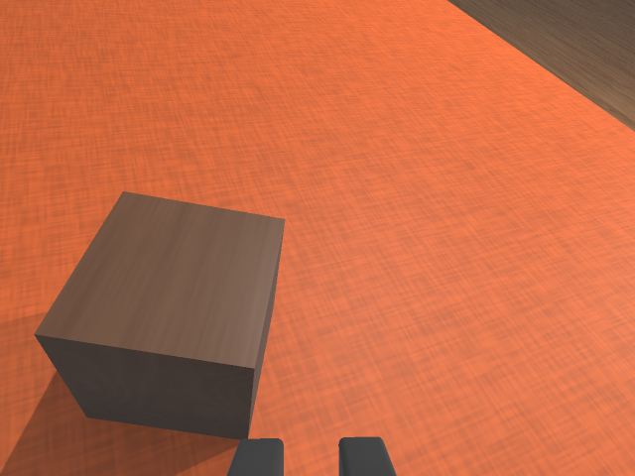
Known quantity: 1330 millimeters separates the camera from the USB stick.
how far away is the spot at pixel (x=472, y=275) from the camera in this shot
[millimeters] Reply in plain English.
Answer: The camera is separated from the spot at pixel (x=472, y=275) by 249 mm.
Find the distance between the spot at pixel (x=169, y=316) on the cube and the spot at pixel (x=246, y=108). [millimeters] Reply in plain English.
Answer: The 3D distance between the spot at pixel (x=169, y=316) on the cube and the spot at pixel (x=246, y=108) comes to 237 mm.
